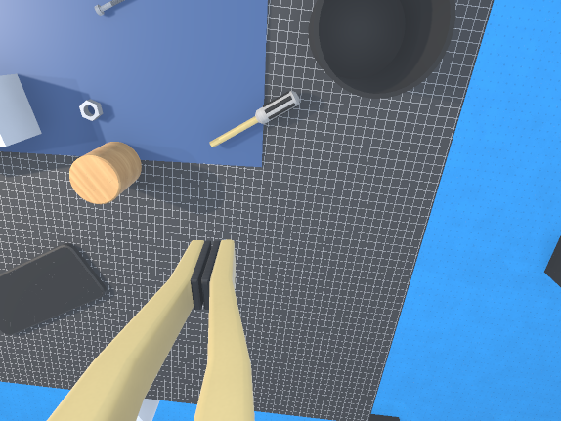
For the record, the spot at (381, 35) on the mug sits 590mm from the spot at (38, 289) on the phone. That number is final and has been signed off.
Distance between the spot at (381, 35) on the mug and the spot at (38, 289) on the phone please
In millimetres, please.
590mm

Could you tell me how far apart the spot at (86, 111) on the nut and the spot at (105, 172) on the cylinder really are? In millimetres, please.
96mm

